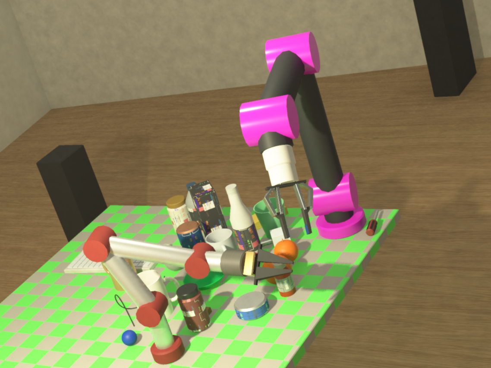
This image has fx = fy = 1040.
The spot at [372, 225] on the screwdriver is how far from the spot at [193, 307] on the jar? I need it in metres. About 0.55 m apart.
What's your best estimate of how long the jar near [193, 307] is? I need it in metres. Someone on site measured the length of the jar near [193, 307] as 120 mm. 0.12 m end to end.
